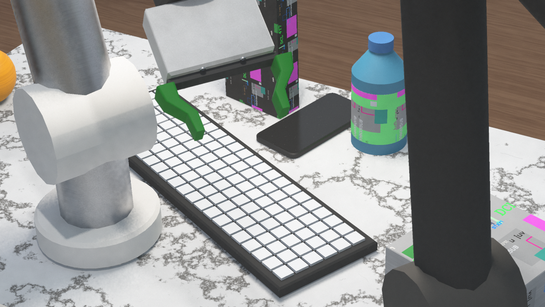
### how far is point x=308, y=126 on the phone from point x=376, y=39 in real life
Around 6.2 in

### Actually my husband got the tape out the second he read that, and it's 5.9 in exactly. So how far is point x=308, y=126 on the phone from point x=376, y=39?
5.9 in

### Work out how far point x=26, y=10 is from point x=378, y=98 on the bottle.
Around 16.2 in

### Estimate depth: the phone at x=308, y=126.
Around 54.5 in

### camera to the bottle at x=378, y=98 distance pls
Around 51.3 in

